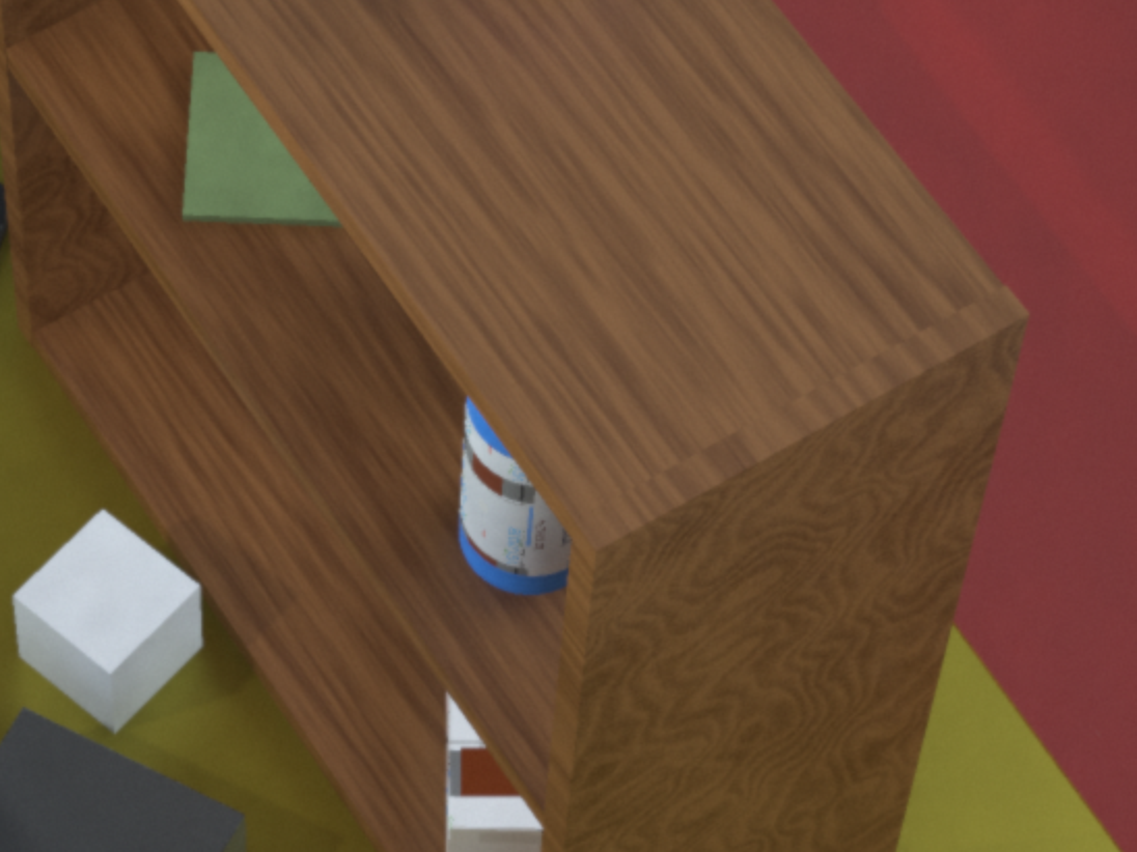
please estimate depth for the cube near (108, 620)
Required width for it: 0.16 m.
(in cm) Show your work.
True span ~ 7.3 cm
Edge pixels: (49, 679), (167, 560)
Apparent span = sqrt((167 - 49)**2 + (679 - 560)**2) = 168 px
Focal length ~ 4800 px
Depth = focal length * true span / apparent span = 4800 * 7.3 / 168 = 208.6 cm
